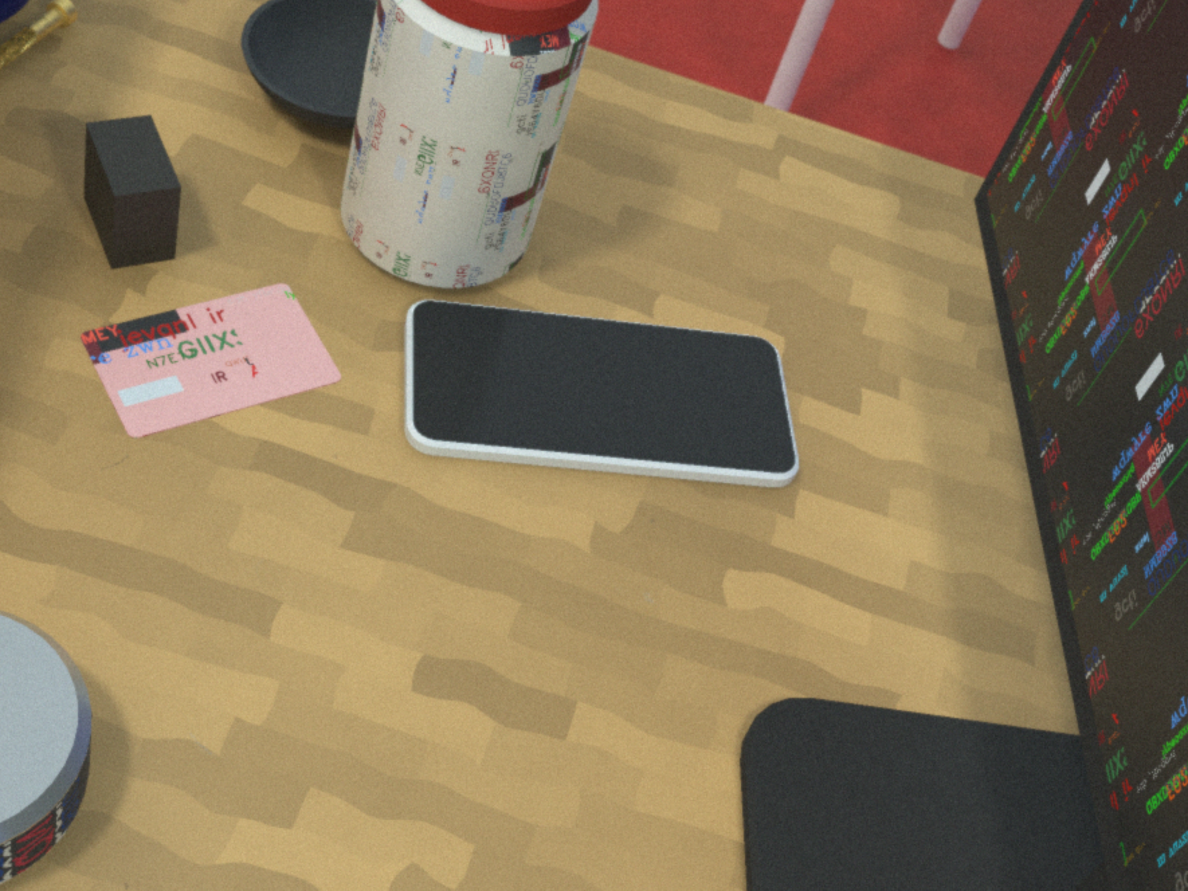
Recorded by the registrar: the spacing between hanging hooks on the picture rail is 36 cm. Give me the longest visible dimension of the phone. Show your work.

Depth: about 70.1 cm
Opposite edges: (406, 375), (789, 411)
Size in pixels = sqrt((789 - 406)^2 + (411 - 375)^2) = 385 px
Focal length: about 1780 px
Physical size = depth * size in pixels / focal length = 70.1 * 385 / 1780 = 15.2 cm
